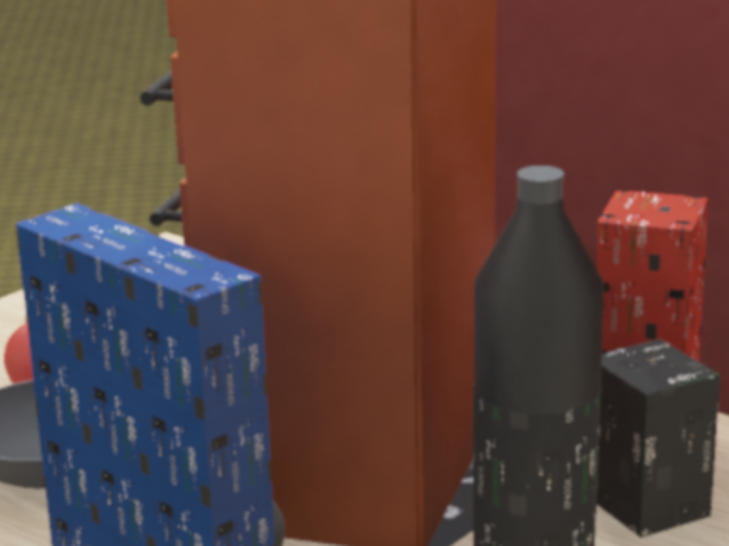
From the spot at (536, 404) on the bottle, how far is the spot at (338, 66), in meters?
0.3 meters
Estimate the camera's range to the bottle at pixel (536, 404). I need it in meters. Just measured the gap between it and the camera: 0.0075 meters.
About 1.3 meters, going by the photo. Is 0.0075 meters a typo?
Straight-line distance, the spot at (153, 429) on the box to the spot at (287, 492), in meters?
0.2 meters
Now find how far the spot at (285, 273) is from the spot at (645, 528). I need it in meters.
0.3 meters
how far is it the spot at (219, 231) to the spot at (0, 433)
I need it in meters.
0.3 meters
